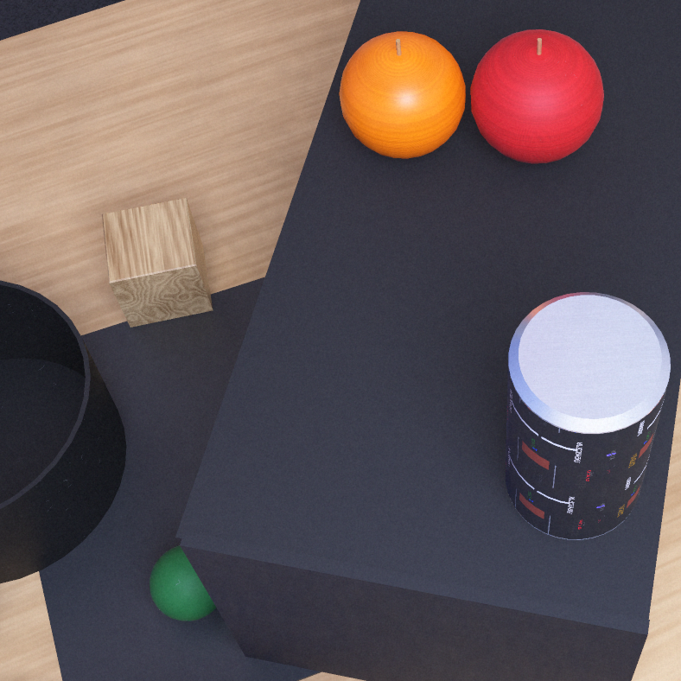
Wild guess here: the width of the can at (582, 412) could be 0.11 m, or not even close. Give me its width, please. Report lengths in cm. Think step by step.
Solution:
Depth: about 50.6 cm
Endpoints: (507, 413), (658, 418)
Span in pixels = sqrt((658 - 507)^2 + (418 - 413)^2) = 151 px
Focal length: about 1230 px
Actual span = depth * span in pixels / focal length = 50.6 * 151 / 1230 = 6.2 cm
